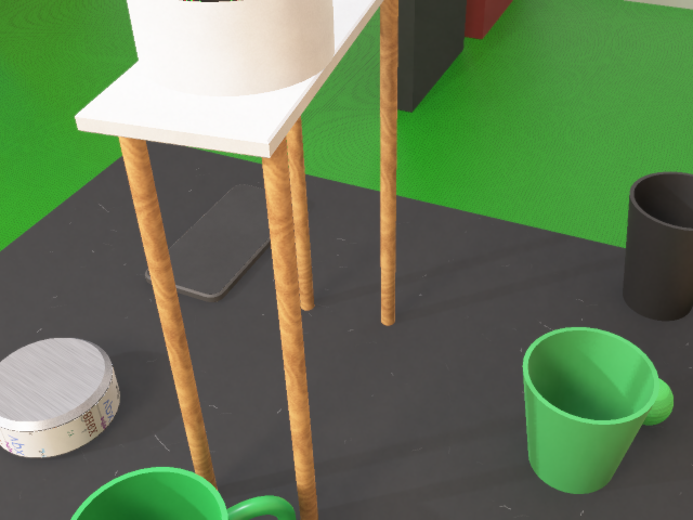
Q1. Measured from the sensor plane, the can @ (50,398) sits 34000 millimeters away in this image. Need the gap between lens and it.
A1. About 544 millimeters, going by the photo. Is 34000 millimeters a typo?

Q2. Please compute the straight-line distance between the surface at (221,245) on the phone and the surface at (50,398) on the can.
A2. around 215 millimeters

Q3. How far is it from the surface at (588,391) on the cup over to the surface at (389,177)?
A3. around 193 millimeters

